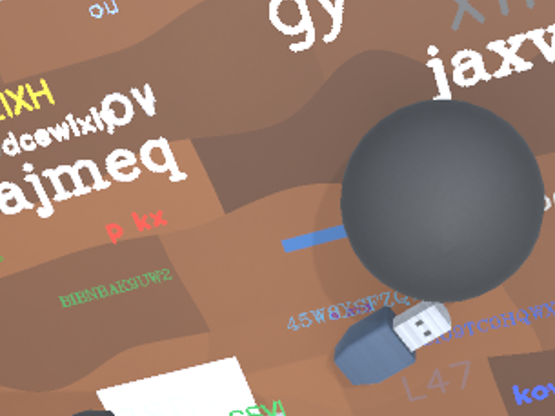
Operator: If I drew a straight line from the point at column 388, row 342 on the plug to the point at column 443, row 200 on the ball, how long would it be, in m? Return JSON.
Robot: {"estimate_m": 0.06}
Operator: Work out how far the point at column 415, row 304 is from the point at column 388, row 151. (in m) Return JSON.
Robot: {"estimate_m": 0.062}
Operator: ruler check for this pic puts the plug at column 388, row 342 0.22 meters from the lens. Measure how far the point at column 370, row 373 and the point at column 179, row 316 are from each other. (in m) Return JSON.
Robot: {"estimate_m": 0.054}
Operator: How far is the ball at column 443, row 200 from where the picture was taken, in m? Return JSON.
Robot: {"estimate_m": 0.168}
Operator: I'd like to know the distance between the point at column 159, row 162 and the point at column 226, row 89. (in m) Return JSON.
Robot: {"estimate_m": 0.026}
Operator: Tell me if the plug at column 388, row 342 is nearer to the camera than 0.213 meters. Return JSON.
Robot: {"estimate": false}
